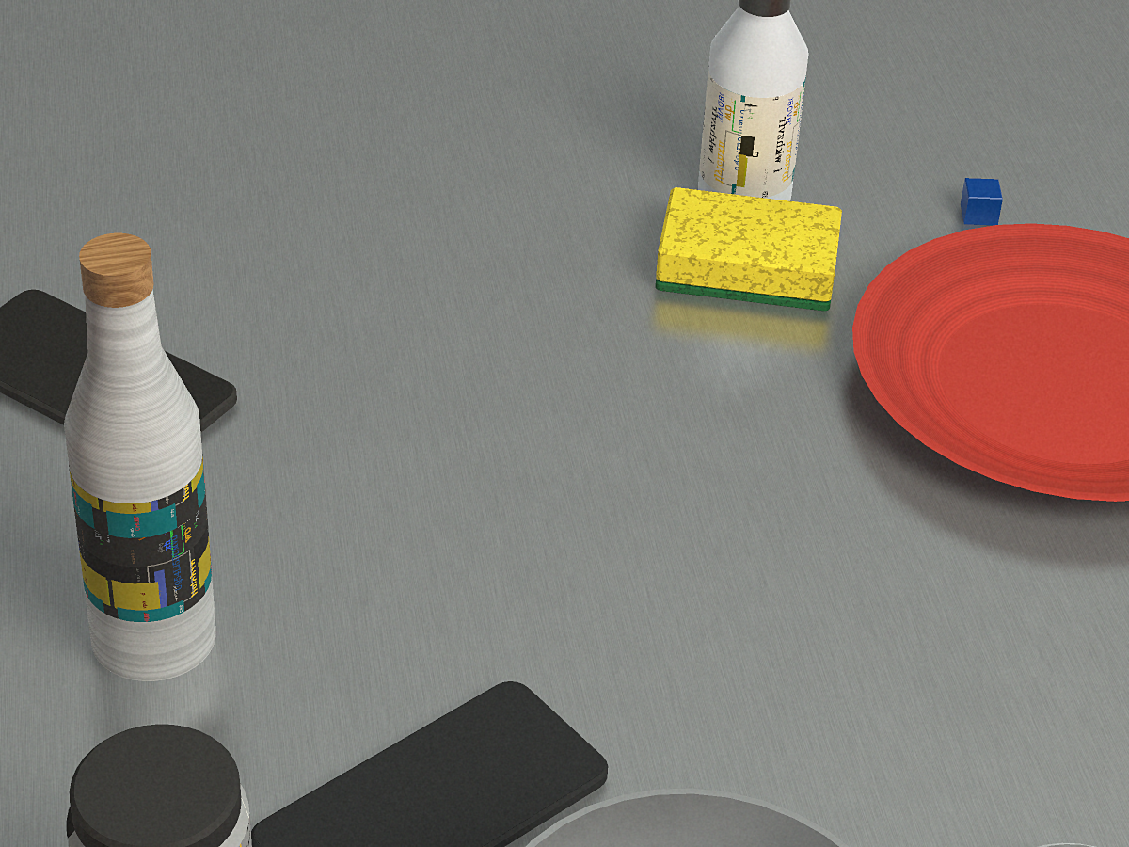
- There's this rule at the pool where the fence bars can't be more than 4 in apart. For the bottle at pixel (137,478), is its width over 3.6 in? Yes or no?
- no
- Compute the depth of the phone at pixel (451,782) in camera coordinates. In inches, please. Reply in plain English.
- Looks like 44.1 in.
